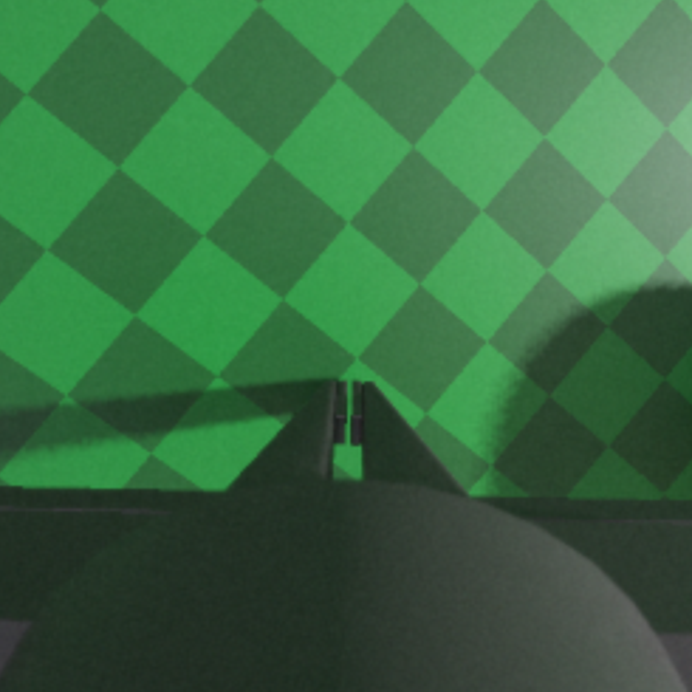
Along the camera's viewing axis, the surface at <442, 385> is 167 millimetres out.
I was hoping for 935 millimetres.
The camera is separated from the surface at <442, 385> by 167 millimetres.
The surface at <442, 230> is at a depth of 154 millimetres.
